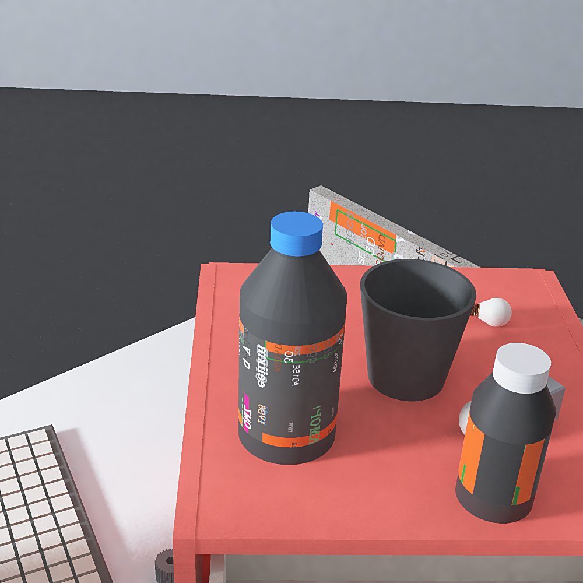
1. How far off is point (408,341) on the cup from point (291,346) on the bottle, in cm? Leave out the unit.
10.6
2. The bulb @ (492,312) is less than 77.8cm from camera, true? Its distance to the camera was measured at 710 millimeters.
Yes
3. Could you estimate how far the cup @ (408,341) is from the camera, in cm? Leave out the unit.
60.3
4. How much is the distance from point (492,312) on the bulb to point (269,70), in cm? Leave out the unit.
312.7
